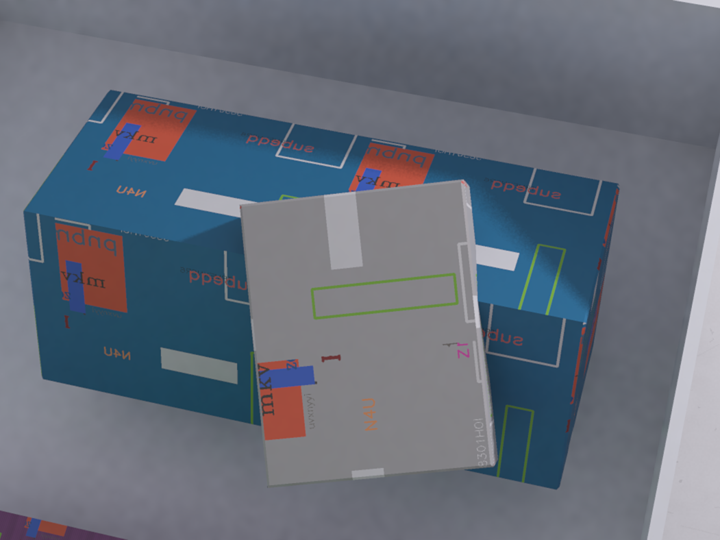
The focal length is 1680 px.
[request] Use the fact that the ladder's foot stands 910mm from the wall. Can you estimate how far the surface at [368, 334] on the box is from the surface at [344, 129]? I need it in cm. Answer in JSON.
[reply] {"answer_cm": 15.6}
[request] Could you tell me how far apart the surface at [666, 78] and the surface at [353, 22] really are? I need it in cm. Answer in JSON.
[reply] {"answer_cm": 11.2}
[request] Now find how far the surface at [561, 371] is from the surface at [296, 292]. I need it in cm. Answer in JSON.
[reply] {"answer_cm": 8.6}
